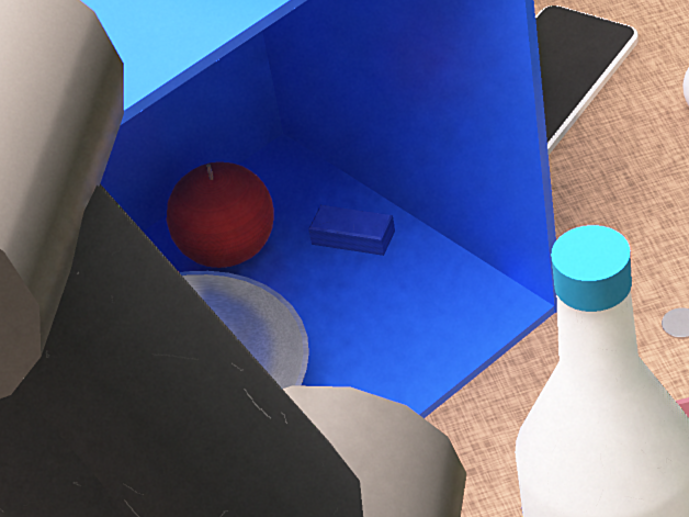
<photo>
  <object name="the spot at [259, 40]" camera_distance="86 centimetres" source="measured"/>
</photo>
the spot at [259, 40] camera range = 86 centimetres
